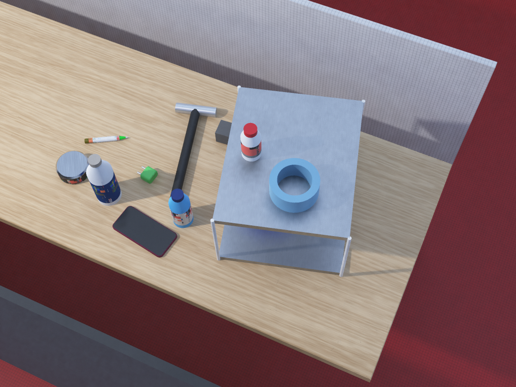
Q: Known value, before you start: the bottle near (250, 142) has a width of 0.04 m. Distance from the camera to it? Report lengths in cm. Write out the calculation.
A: Real size = 4.0 cm (given)
Opposite edges: (241, 142), (261, 142)
Size in pixels = 261 − 241 = 20 px
Focal length ≈ 720 px
Distance from the camera = focal length × real size / size in pixels = 720 × 4.0 / 20 = 144.0 cm
